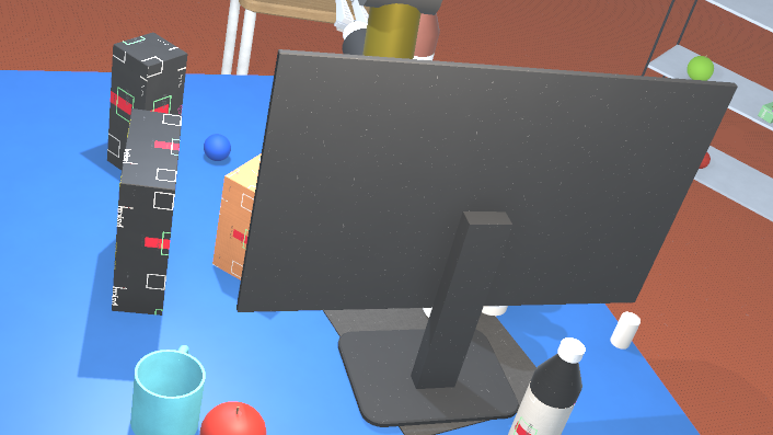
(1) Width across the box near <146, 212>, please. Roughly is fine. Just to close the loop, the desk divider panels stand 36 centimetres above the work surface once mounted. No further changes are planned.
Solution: 6 centimetres
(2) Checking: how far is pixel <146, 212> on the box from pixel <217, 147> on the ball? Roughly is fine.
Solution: 40 centimetres
